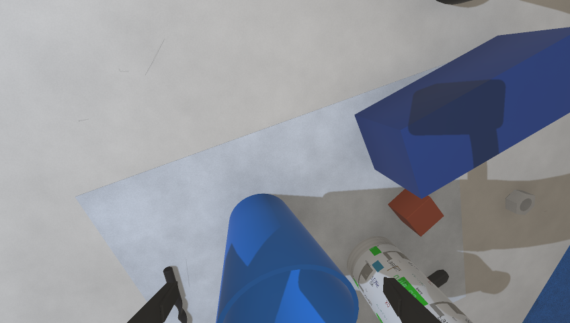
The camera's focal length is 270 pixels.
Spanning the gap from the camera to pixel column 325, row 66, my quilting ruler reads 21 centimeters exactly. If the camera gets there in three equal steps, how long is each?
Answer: That would be 7 centimeters.
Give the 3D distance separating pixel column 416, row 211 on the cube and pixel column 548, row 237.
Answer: Straight line: 24.6 centimeters.
